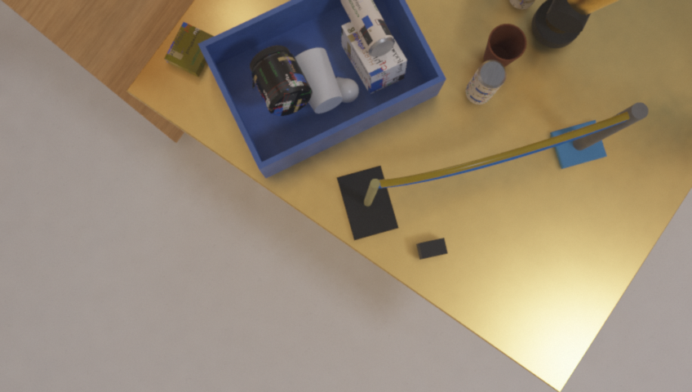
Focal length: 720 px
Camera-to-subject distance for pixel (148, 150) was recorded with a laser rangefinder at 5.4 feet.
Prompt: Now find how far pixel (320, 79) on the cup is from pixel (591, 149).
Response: 1.3 feet.

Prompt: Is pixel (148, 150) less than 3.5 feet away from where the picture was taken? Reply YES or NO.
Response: NO.

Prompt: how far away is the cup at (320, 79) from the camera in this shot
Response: 3.2 feet.

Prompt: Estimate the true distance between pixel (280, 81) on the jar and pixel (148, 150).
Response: 2.6 feet.

